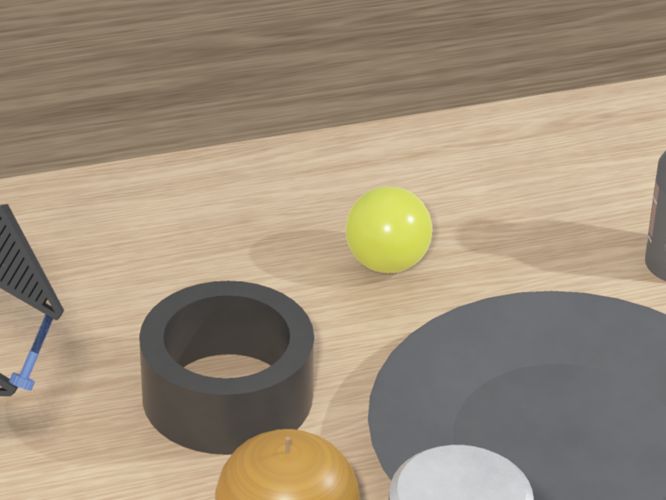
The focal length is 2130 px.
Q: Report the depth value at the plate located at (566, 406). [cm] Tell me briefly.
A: 130 centimetres, roughly.
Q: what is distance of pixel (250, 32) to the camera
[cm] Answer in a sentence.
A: It's about 284 centimetres away.
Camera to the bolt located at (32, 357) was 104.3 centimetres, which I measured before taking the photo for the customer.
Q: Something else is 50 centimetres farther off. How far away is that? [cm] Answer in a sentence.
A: It works out to 154.3 centimetres.
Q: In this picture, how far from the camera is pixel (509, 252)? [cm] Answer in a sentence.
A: That's 142.5 centimetres.
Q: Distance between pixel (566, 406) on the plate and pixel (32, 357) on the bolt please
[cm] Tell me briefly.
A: 39 centimetres
